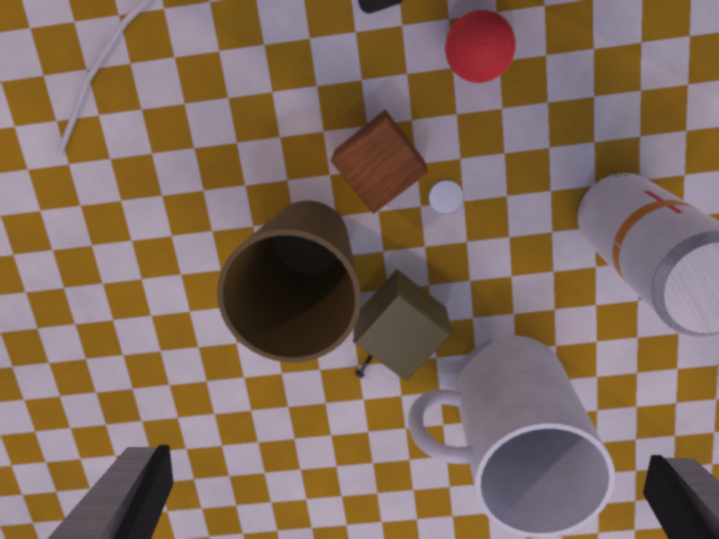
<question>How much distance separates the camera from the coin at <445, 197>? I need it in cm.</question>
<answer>About 42.9cm.</answer>
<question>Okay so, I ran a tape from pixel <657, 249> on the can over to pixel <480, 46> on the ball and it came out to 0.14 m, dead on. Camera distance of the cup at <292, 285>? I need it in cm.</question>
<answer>About 42cm.</answer>
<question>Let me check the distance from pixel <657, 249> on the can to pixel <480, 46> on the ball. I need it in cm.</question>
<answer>14cm.</answer>
